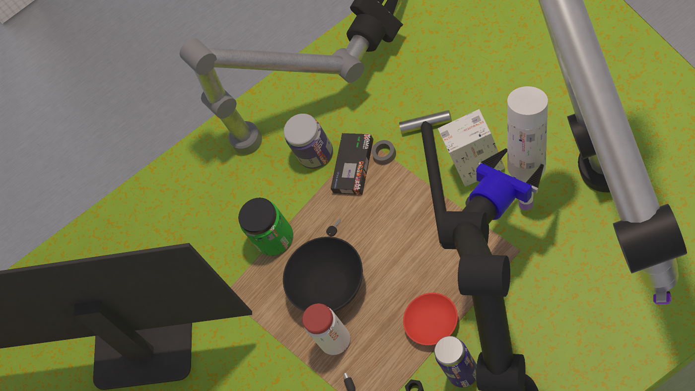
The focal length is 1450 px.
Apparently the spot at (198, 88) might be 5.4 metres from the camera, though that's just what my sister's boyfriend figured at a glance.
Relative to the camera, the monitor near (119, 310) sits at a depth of 2.89 metres.
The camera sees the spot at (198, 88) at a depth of 4.48 metres.
